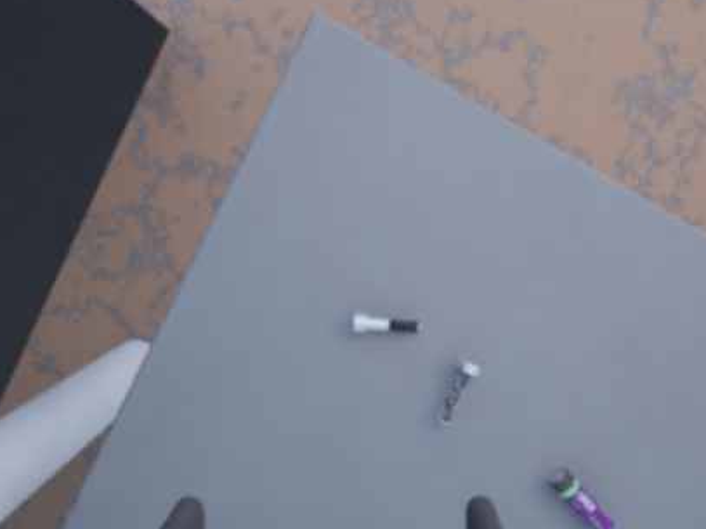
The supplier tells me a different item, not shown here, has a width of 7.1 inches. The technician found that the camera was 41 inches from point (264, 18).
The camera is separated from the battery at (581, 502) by 14.6 inches.
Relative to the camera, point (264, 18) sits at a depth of 41 inches.
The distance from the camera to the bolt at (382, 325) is 14.4 inches.
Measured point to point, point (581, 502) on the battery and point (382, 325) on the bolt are 6.4 inches apart.
